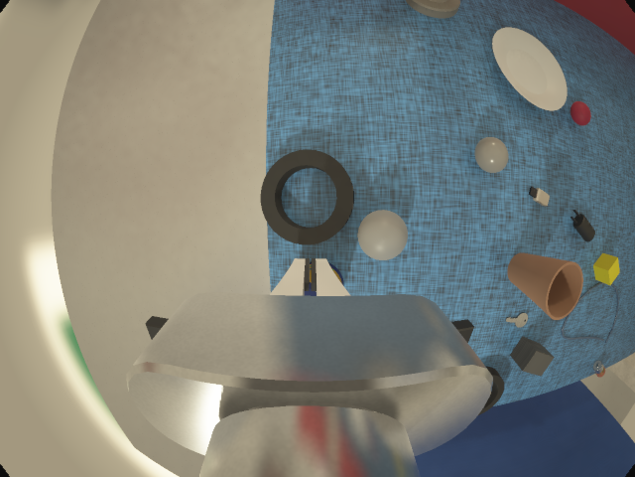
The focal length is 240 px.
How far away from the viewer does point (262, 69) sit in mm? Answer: Around 1147 mm
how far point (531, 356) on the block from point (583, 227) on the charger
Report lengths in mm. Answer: Around 206 mm
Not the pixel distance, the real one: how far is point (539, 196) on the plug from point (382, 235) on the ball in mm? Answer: Around 245 mm
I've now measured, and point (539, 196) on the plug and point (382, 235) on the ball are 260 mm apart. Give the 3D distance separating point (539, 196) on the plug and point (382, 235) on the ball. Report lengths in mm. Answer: 260 mm
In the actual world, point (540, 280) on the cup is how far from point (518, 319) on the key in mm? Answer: Around 135 mm
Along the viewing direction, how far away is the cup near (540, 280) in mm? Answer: Around 190 mm
